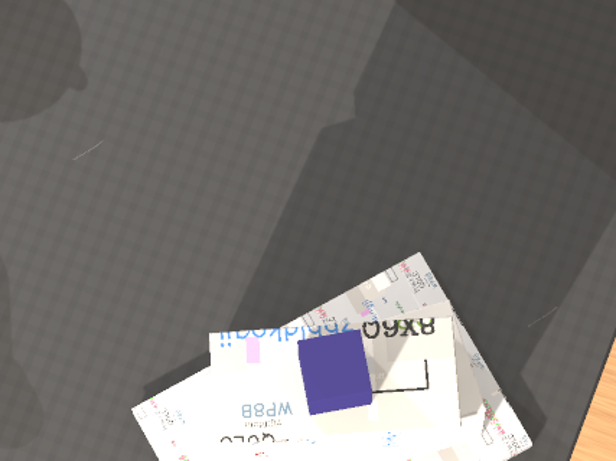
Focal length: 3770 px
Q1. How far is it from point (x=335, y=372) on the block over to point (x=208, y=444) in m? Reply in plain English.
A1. I'd say 0.12 meters.

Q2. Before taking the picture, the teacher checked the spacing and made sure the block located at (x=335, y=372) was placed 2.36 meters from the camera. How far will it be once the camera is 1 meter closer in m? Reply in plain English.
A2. That would be 1.36 meters.

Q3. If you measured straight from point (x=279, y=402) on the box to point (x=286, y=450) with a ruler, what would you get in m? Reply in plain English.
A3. It comes to 0.04 meters.

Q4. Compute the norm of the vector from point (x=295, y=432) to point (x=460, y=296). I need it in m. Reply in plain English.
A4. It comes to 0.23 meters.

